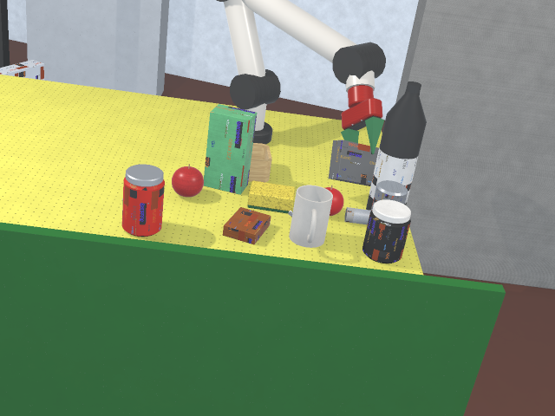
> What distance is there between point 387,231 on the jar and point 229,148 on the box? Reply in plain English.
Looks like 41.2 cm.
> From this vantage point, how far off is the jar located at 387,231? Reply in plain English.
It's about 142 cm away.
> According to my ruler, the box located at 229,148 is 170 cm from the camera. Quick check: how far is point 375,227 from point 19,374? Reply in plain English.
75.5 cm
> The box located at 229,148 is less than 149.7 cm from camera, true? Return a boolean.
false
